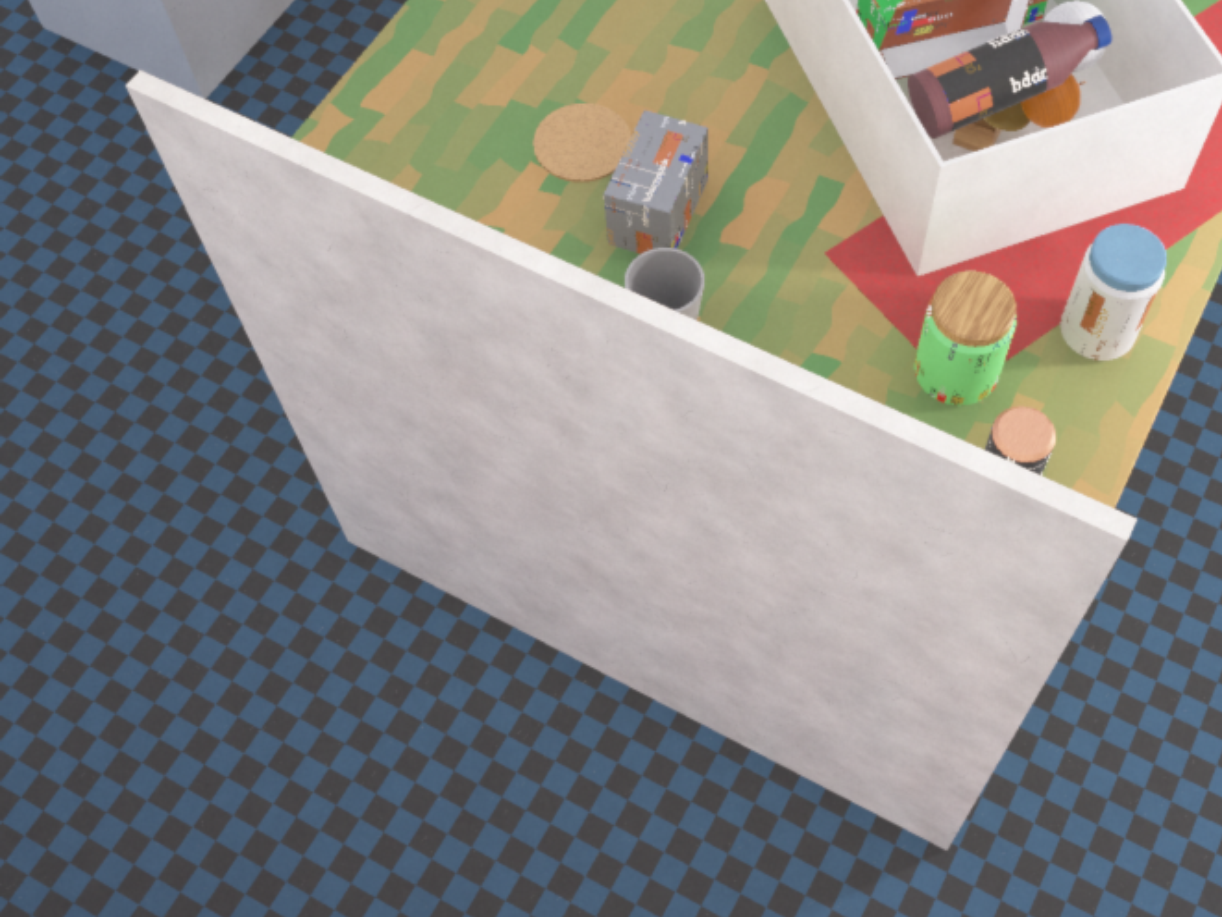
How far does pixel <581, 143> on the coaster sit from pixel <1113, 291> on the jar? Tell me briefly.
That's roughly 0.57 metres.
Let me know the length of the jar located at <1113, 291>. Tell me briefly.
I make the jar located at <1113, 291> about 0.14 metres.
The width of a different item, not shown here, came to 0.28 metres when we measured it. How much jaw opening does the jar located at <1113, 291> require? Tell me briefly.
Approximately 0.07 metres.
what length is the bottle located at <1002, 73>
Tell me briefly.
I'd say 0.2 metres.
